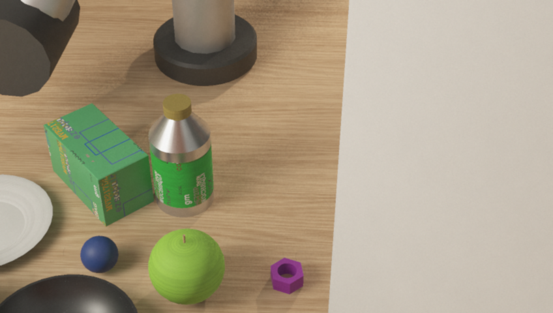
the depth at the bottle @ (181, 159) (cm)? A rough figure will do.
96
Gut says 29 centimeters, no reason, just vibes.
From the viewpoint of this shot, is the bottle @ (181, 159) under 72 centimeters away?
Nope.
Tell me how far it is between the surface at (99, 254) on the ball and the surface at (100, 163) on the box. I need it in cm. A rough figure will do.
11
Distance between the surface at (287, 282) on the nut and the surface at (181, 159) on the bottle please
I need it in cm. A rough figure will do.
17
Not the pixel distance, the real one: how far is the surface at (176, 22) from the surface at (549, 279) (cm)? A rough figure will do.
84
